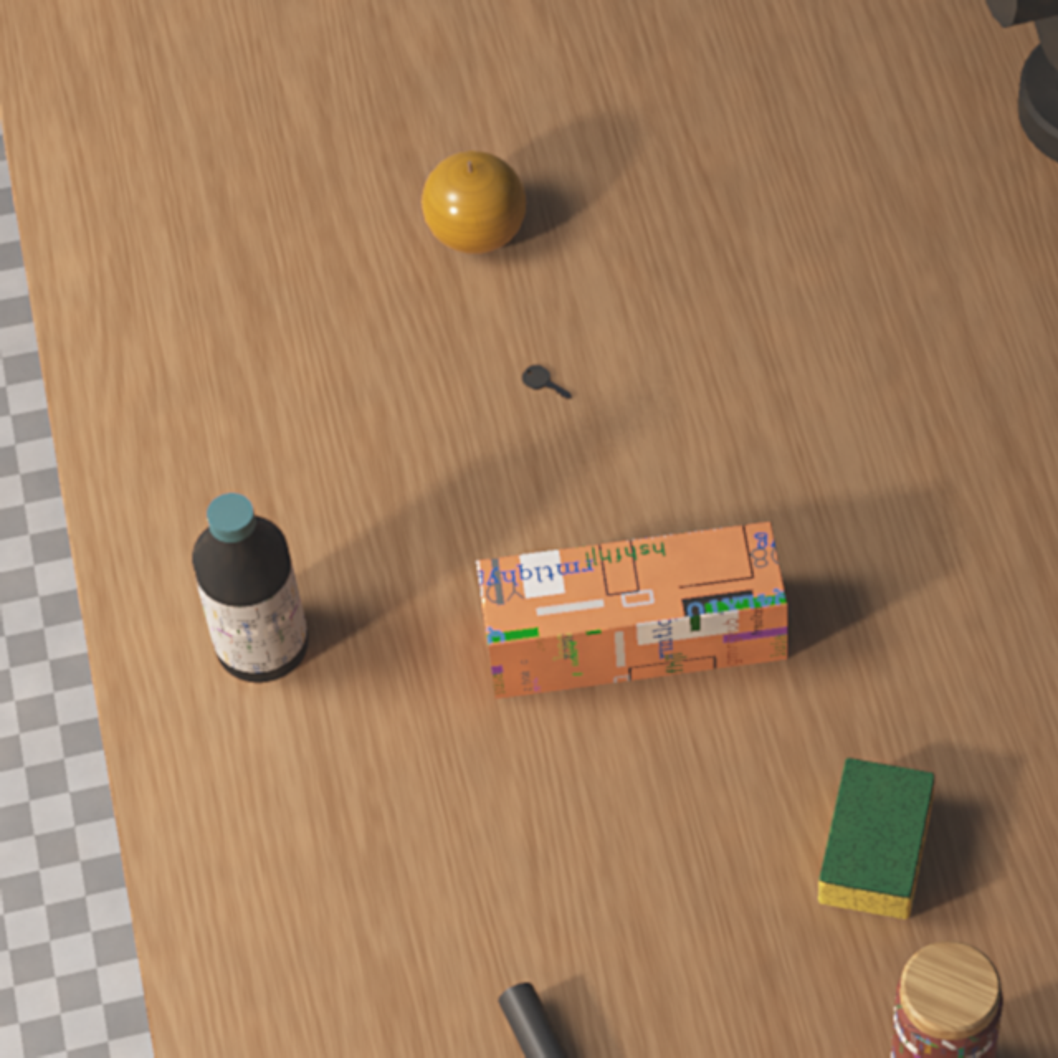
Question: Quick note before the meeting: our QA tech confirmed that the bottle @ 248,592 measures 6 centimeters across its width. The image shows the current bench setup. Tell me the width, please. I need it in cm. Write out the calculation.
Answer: Physical span = 6.0 cm, as given
Answer: 6.0 cm
